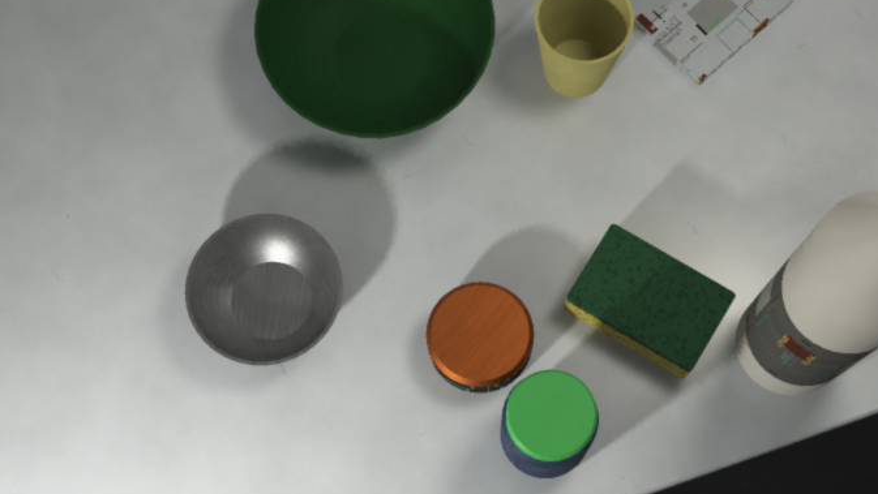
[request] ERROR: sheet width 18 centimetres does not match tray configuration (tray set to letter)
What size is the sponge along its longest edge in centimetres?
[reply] 11.1 centimetres
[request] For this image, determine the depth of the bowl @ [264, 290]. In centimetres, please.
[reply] 98.4 centimetres
